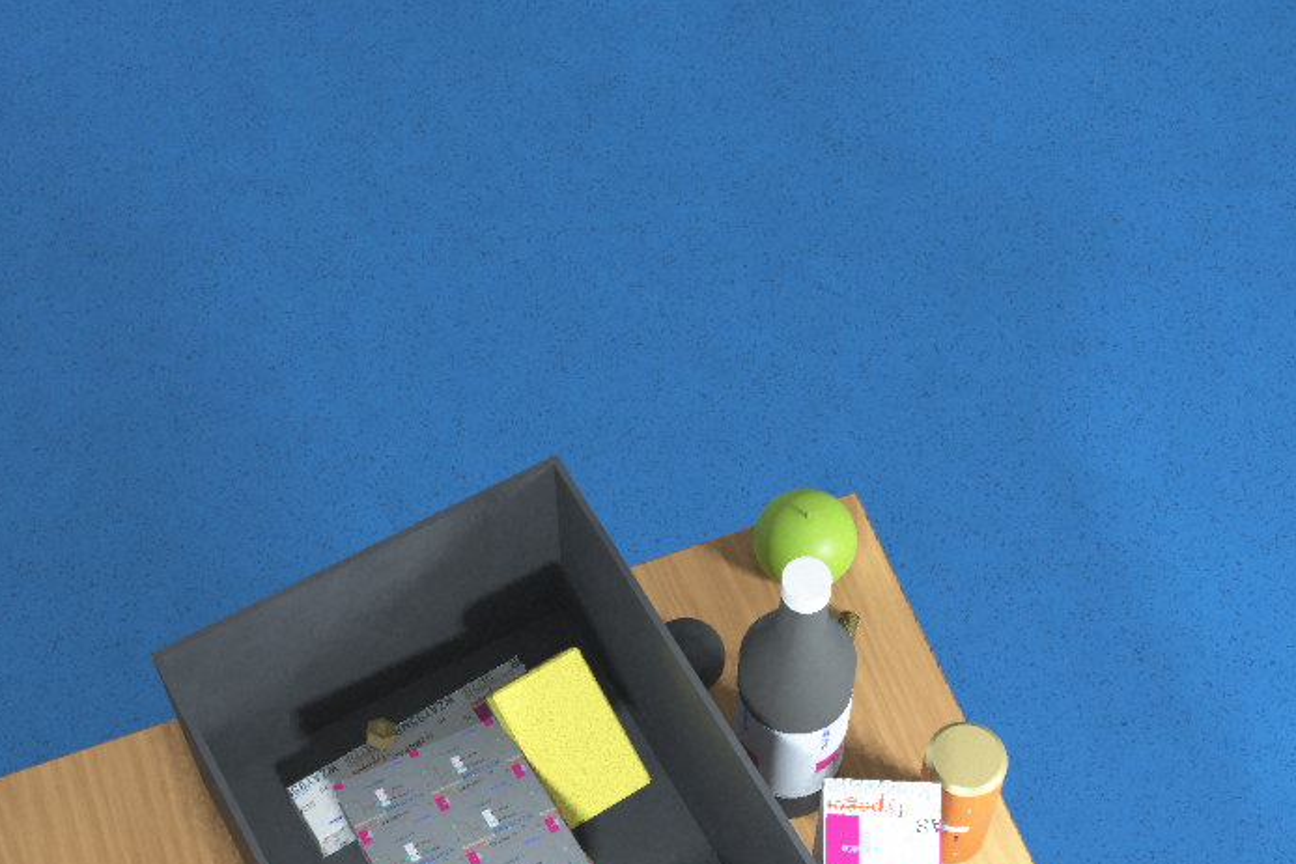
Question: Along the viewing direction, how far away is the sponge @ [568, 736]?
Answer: 1.68 m

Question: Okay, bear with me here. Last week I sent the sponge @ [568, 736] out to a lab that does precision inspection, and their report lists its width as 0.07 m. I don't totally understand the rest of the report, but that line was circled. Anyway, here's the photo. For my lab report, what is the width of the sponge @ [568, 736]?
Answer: 0.07 m

